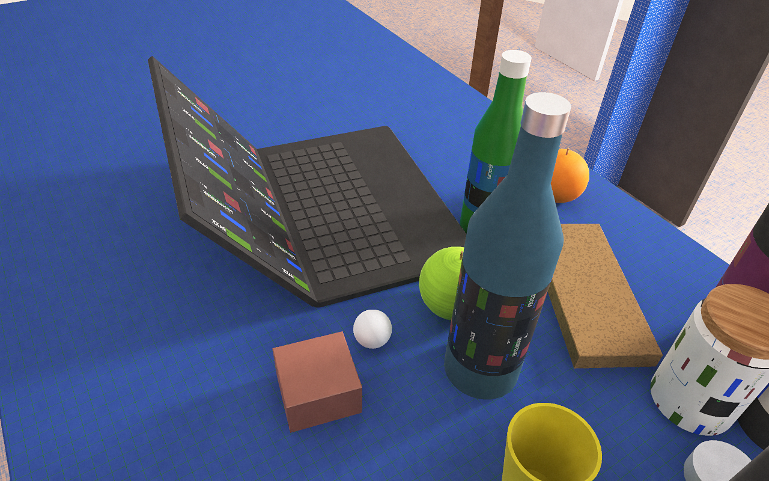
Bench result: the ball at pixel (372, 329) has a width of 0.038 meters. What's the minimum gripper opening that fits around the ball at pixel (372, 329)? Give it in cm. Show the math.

Real size ≈ 3.8 cm (as stated)
Answer: 3.8 cm
